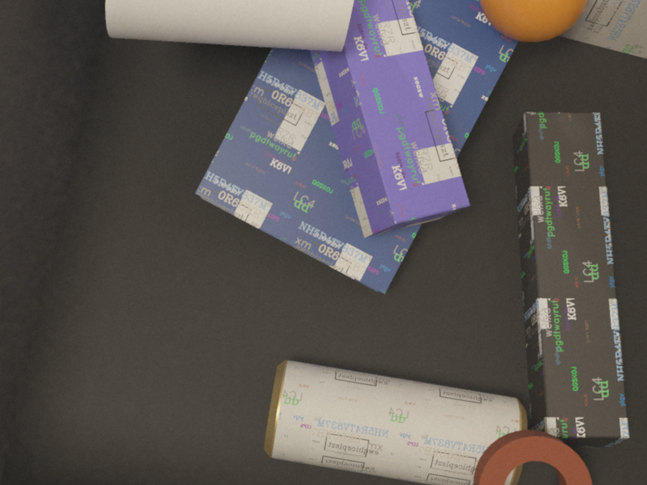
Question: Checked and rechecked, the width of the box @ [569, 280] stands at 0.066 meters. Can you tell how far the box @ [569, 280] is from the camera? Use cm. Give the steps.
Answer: Physical size ≈ 6.6 cm (given)
Edge pixels: (522, 283), (613, 275)
Size in the image = sqrt((613 - 522)^2 + (283 - 275)^2) = 91 px
Focal length ≈ 1140 px
Distance = focal length * physical size / size in the image = 1140 * 6.6 / 91 = 82.7 cm
